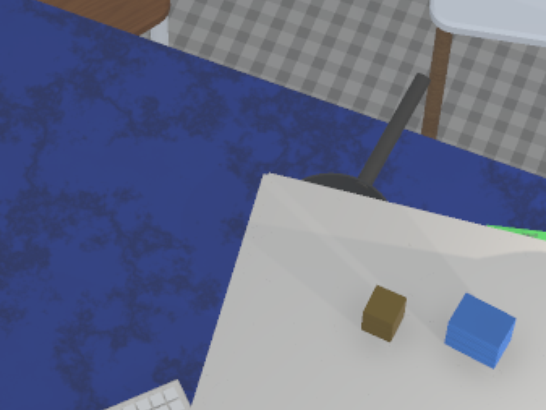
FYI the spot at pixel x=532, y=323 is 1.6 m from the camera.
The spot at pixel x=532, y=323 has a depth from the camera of 1.6 m.
